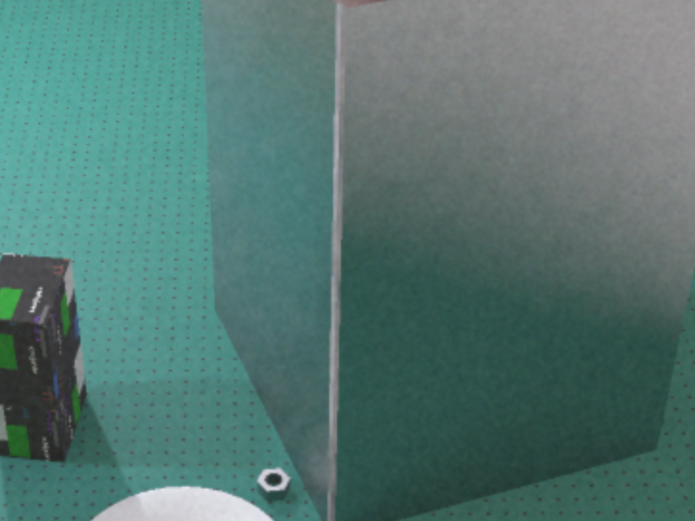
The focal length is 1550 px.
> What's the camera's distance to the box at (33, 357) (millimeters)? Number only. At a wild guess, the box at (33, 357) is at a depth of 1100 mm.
1317
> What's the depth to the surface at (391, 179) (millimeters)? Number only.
1118
